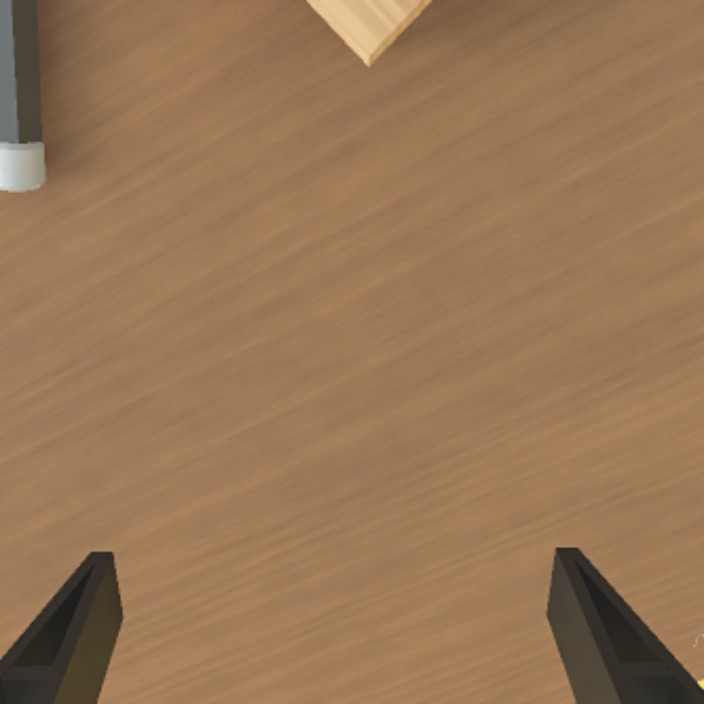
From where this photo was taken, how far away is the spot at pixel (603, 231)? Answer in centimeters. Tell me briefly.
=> Looks like 14.8 cm.
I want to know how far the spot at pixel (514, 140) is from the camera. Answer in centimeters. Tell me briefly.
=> Estimated at 14 cm.
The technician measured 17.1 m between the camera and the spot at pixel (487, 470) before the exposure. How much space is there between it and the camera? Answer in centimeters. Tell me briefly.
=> Roughly 17.1 cm. The 17.1 m figure must have the wrong number or unit.
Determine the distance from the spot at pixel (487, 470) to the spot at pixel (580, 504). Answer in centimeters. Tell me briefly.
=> Roughly 2.4 cm in a straight line.
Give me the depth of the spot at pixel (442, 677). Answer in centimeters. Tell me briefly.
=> About 19.7 cm.
